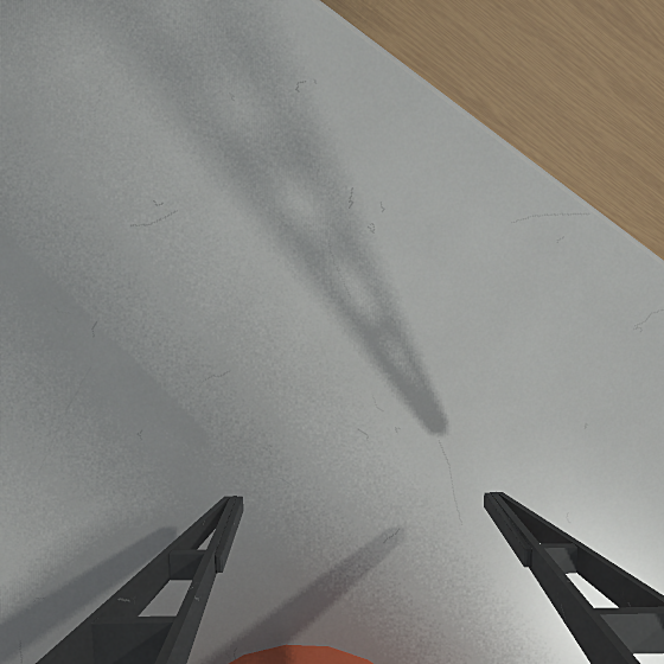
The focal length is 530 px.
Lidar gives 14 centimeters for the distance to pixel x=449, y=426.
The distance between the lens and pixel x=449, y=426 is 14 centimeters.
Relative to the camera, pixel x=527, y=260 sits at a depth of 13.3 centimeters.
